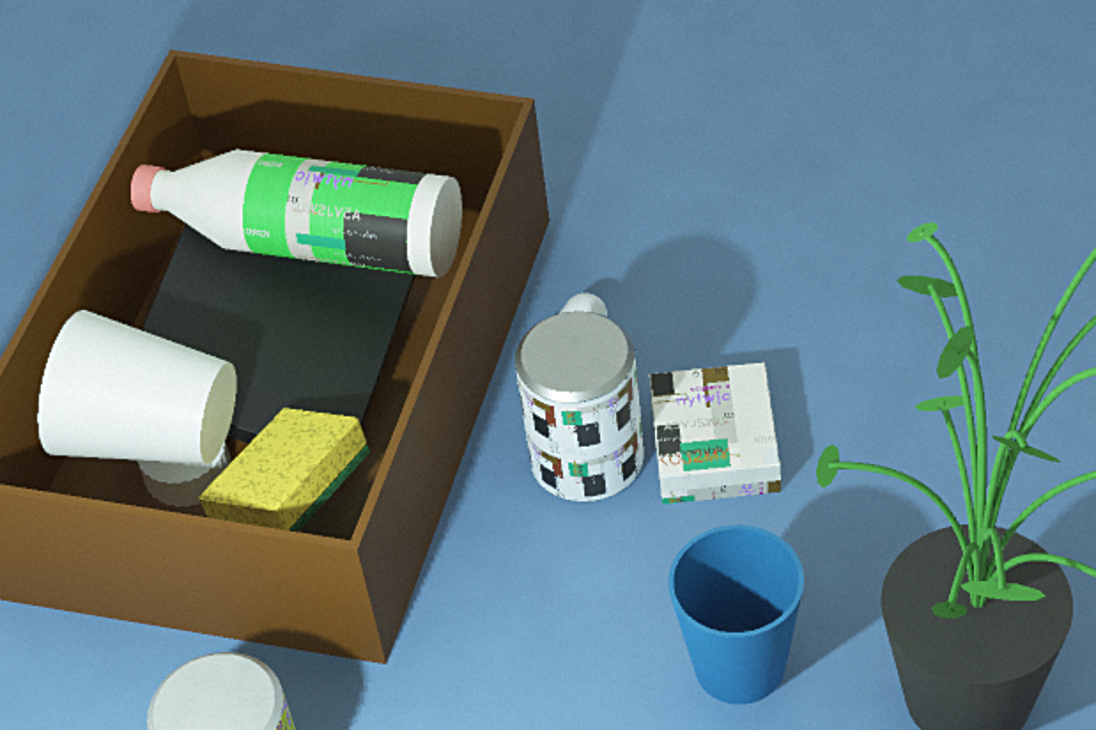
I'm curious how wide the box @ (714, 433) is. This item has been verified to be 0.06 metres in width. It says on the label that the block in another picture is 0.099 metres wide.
0.06 metres.
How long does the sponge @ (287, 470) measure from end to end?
0.07 metres.
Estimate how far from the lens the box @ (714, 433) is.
1.19 metres.
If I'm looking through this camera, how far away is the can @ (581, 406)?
1.13 metres.
